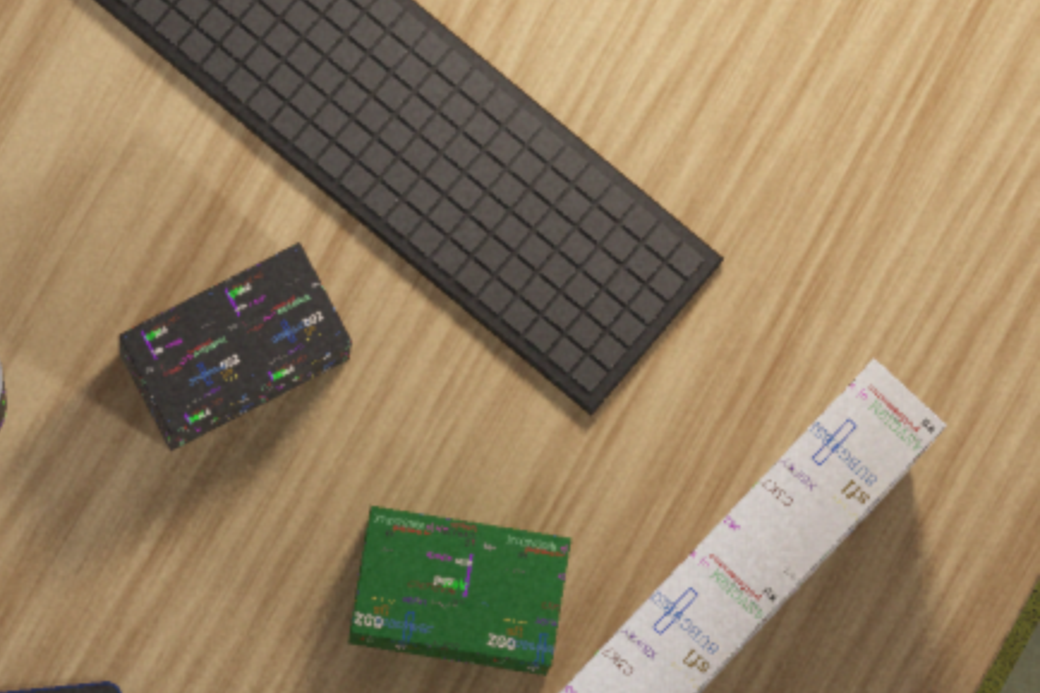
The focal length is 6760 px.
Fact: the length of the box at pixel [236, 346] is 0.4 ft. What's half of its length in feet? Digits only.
0.2
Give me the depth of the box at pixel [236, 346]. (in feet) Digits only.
12.8
